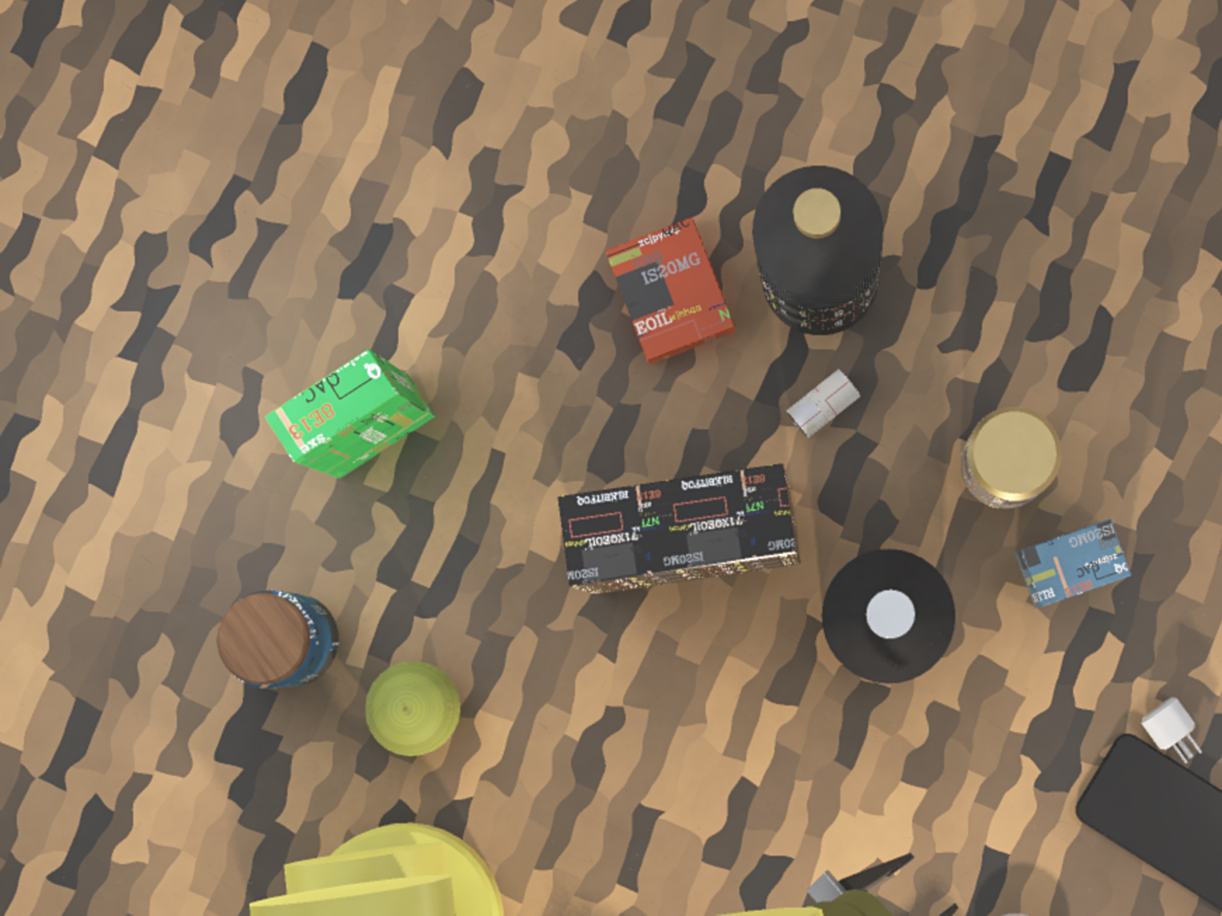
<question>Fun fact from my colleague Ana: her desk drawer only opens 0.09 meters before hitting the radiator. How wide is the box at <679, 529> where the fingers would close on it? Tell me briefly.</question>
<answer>Around 0.07 meters across.</answer>
